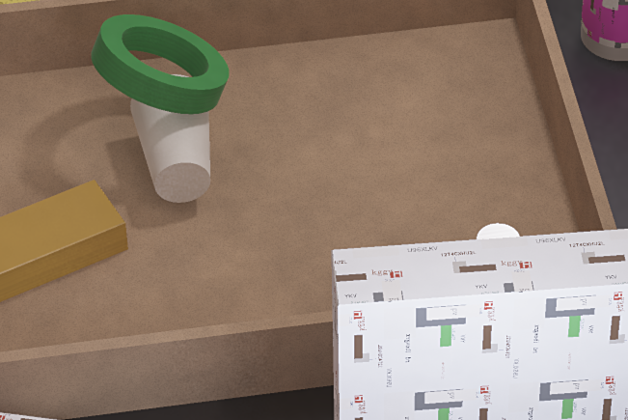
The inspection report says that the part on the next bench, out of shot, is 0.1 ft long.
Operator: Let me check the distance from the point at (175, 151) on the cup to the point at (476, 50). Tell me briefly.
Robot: Close to 1 ft.
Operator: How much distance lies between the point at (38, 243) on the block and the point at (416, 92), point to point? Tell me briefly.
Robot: approx 1.2 ft
